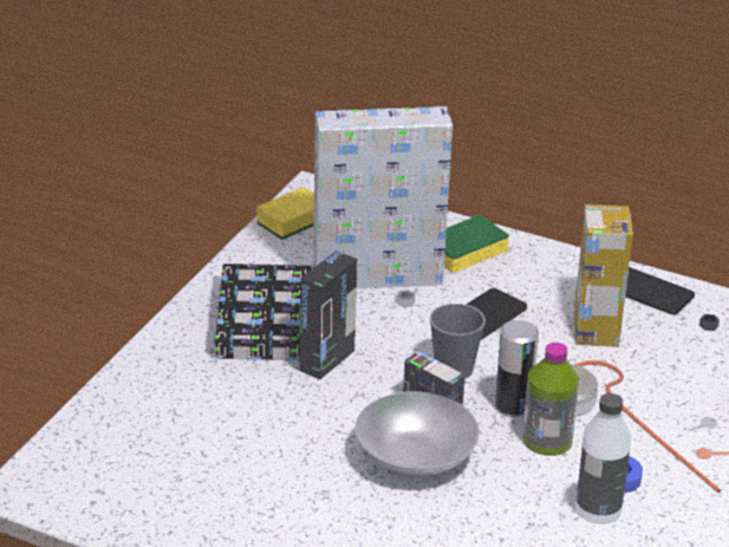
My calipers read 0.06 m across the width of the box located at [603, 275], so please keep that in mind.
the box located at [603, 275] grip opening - 0.06 m
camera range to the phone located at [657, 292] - 2.62 m
